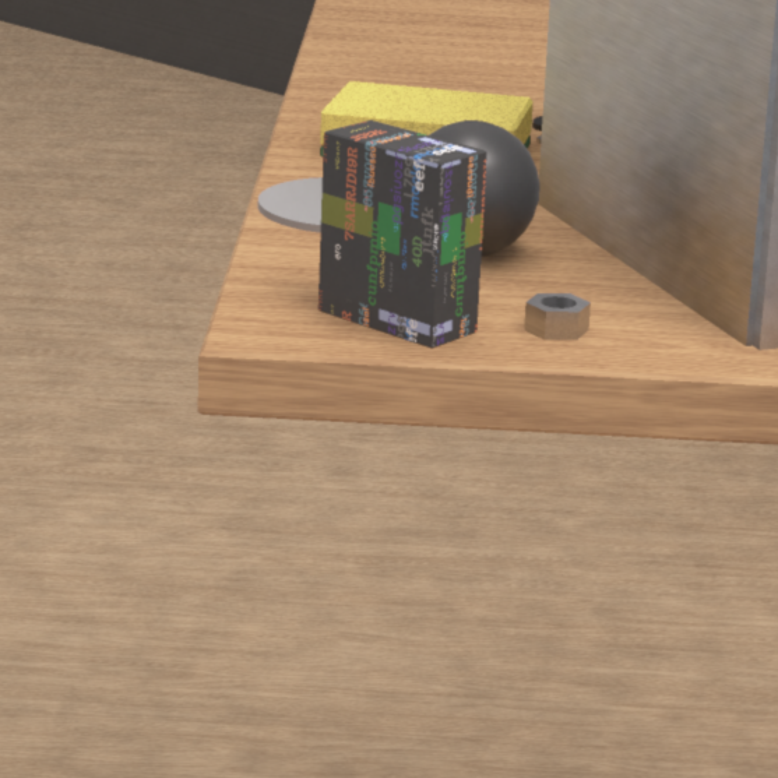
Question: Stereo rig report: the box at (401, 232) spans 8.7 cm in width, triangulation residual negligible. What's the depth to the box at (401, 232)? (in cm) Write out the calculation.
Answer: Actual size ≈ 8.7 cm (from the question)
Edges: (321, 230), (480, 238)
Size in the image = √((480 - 321)² + (238 - 230)²) = 159 px
Focal length ≈ 2570 px
Depth = focal length × actual size / size in the image = 2570 × 8.7 / 159 = 140.6 cm
